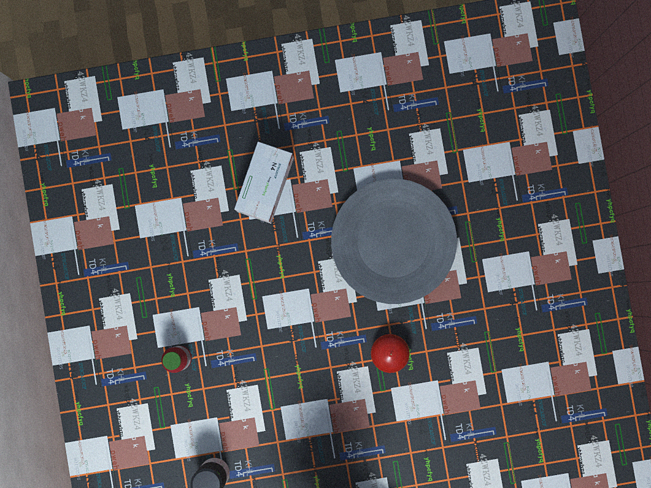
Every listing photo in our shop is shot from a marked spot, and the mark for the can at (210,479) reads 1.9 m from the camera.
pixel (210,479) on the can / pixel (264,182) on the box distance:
0.51 m
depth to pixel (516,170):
2.05 m
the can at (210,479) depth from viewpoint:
1.9 m
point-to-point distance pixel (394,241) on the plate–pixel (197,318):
0.37 m
